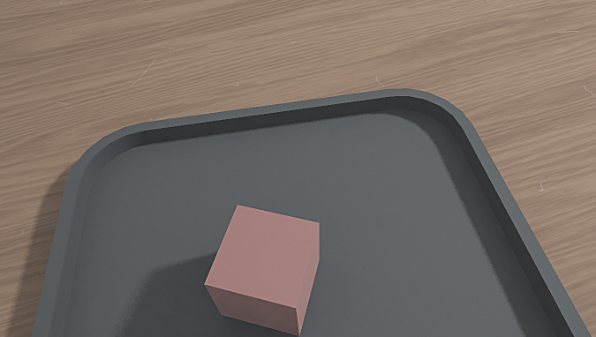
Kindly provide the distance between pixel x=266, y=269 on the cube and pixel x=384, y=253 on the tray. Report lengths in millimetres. roughly 66 mm
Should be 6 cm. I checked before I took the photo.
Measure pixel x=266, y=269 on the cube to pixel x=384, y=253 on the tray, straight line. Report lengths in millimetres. 60 mm
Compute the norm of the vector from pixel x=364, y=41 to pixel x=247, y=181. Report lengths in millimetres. roughly 129 mm
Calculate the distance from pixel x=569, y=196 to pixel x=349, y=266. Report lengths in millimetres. roughly 112 mm
